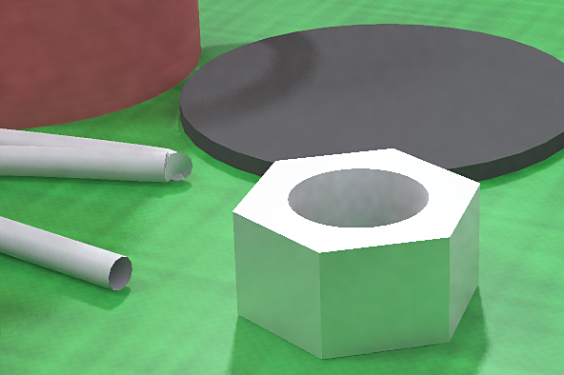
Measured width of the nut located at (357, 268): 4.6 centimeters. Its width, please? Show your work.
Real size = 4.6 cm (given)
So the width is 4.6 cm.
